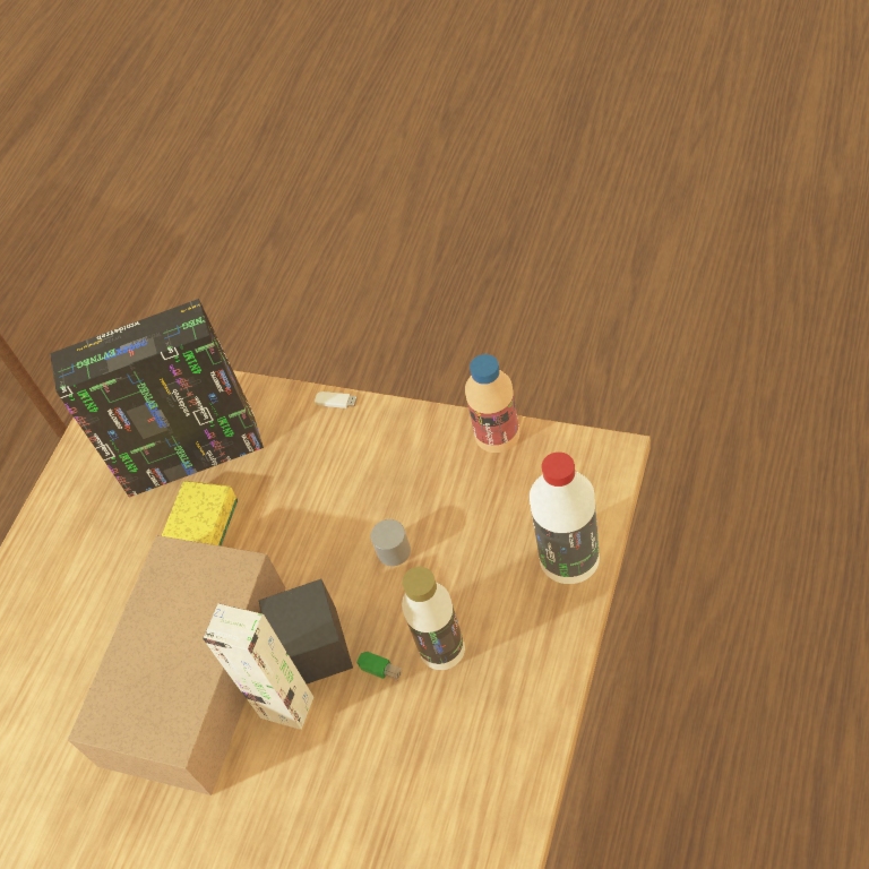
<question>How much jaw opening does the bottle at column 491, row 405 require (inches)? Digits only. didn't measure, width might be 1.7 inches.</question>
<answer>1.9</answer>
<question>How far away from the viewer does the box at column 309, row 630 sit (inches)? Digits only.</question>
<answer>44.6</answer>
